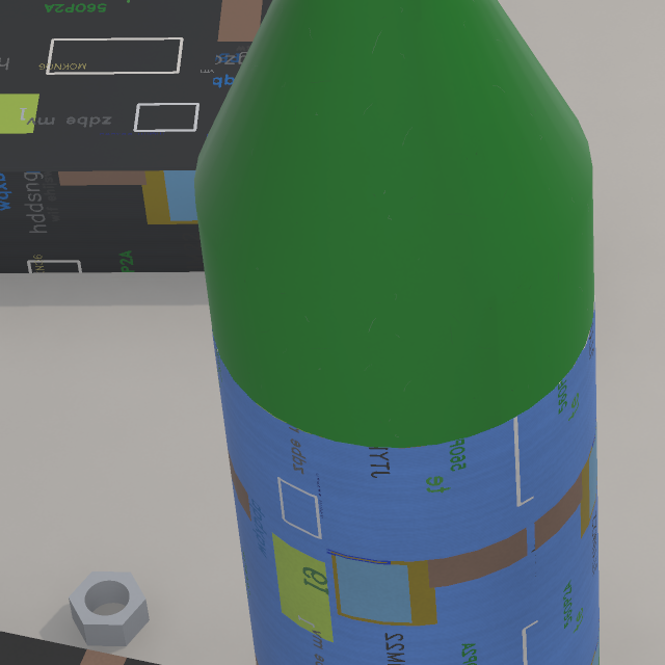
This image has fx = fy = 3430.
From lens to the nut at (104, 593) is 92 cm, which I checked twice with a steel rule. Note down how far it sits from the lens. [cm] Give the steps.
Distance from the camera: about 92.0 cm (given)
No estimate is needed, so the answer is 92.0 cm.
